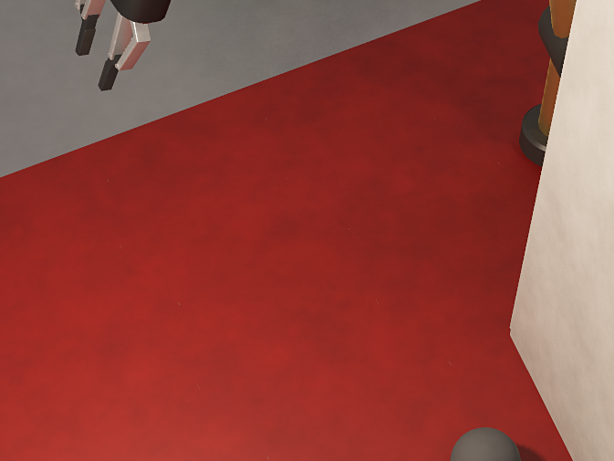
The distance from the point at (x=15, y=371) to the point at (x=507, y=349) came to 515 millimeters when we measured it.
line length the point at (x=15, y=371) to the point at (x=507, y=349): 515 millimeters
